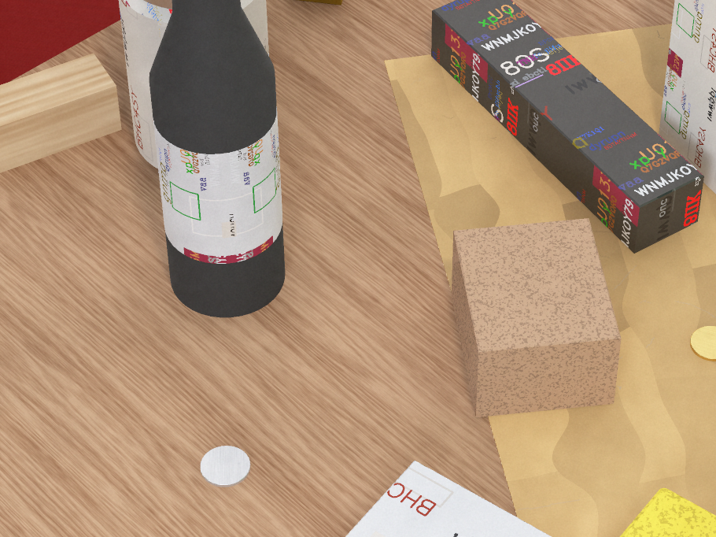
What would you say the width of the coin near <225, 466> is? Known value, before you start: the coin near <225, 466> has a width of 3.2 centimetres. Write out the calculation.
True size = 3.2 cm (your figure)
Answer: 3.2 cm
